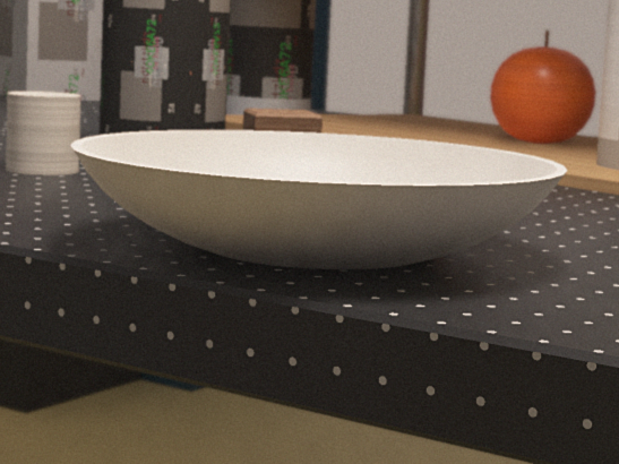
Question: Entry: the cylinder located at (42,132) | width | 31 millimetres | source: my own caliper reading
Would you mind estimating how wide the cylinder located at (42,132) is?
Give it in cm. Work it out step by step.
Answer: Real size = 3.1 cm, as given
Answer: 3.1 cm
